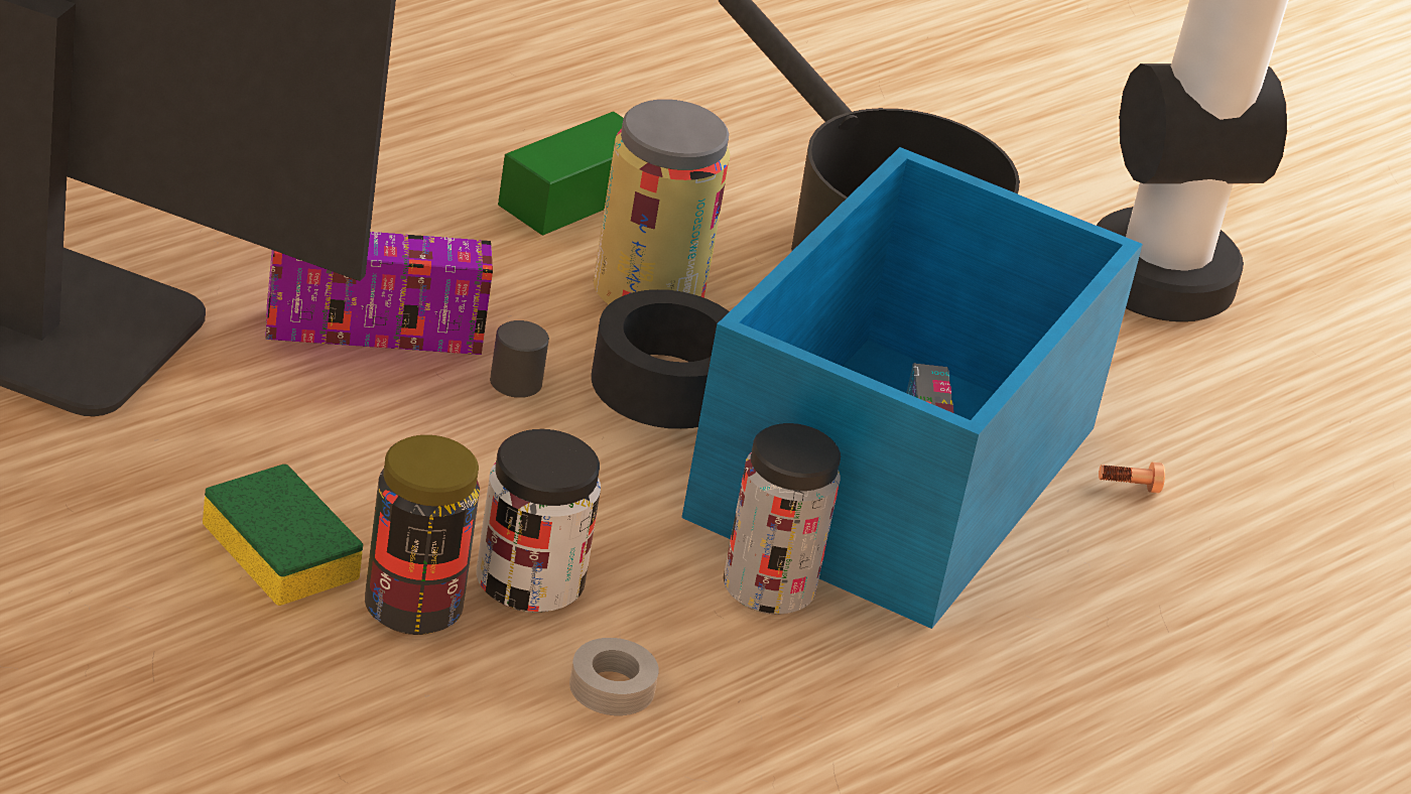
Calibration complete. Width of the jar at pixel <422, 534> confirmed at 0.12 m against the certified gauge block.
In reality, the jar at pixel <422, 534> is 0.12 m wide.
